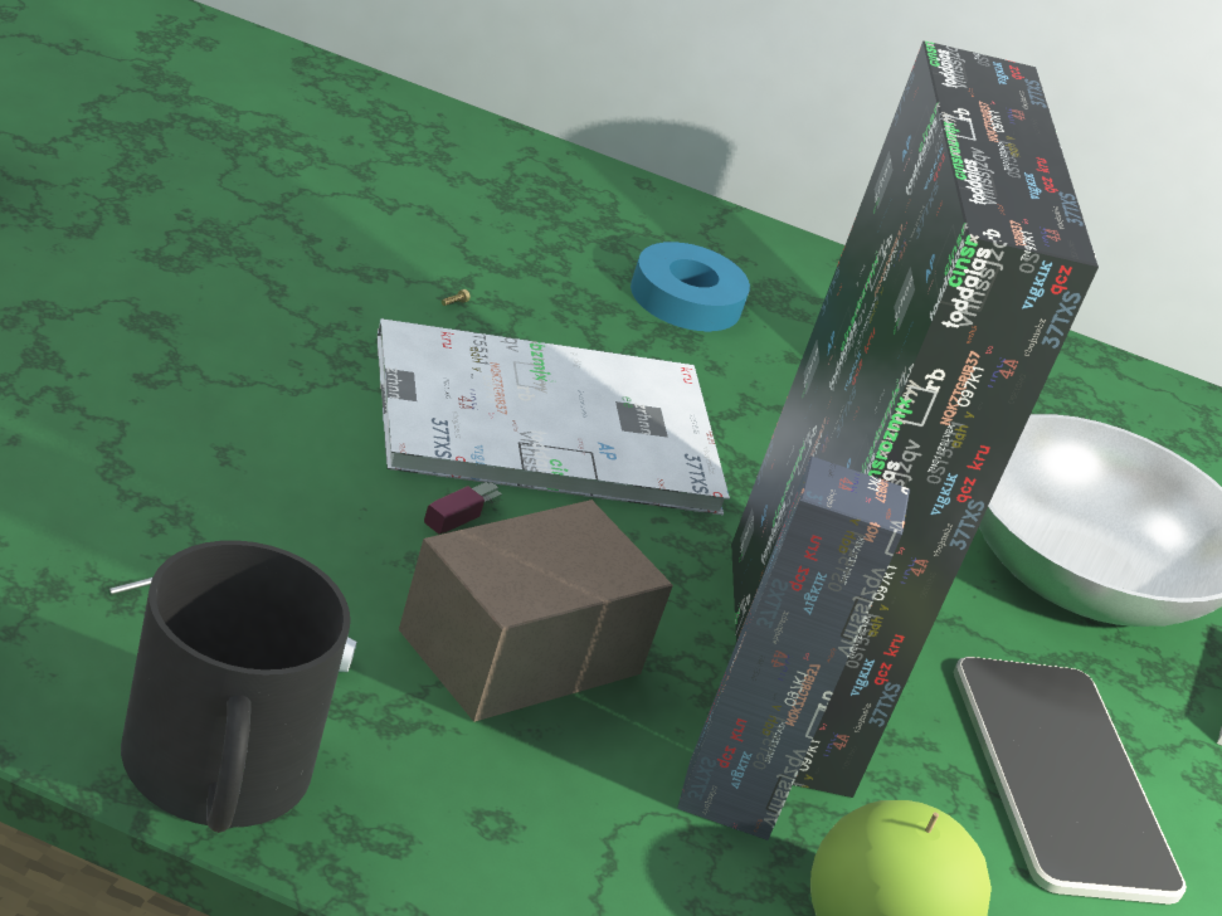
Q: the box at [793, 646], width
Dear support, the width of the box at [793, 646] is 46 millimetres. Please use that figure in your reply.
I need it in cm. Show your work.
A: Actual size ≈ 4.6 cm (as stated)
There's nothing to calculate: the width is 4.6 cm.
